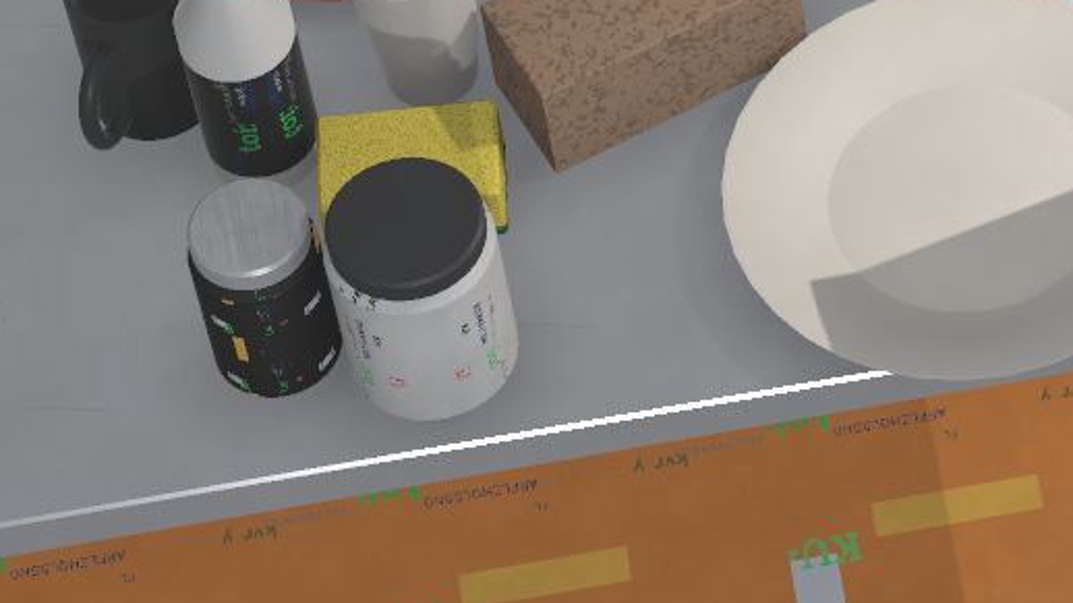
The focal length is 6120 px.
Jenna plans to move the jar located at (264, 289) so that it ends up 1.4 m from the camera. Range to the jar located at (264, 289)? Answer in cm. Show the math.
Actual span ≈ 6.3 cm
Opposite edges: (200, 303), (325, 272)
Span in the image = √((325 - 200)² + (303 - 272)²) = 129 px
Depth = focal length × actual span / span in the image = 6120 × 6.3 / 129 = 298.9 cm
